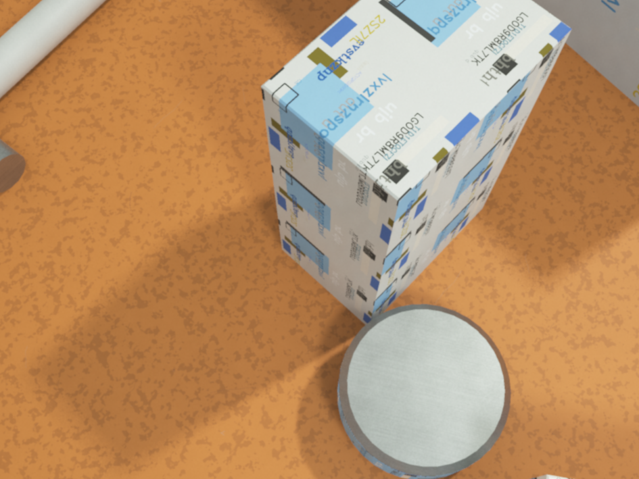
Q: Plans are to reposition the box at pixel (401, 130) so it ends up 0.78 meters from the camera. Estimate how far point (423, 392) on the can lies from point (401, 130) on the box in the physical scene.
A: 0.152 meters.
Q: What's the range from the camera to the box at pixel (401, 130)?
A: 0.266 meters.
